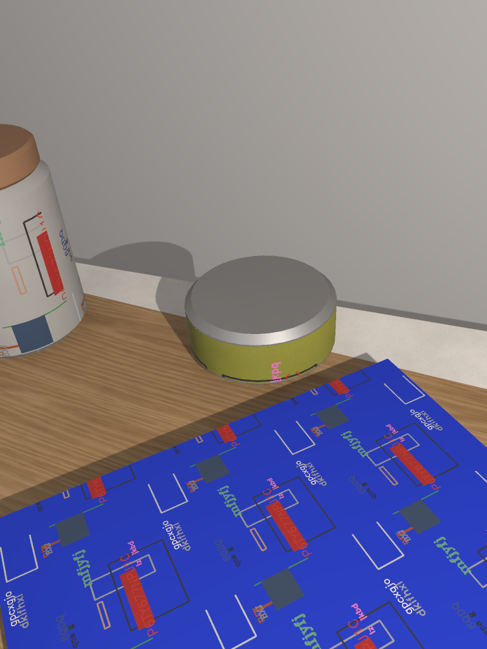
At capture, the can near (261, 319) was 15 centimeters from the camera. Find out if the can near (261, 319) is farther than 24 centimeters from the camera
No
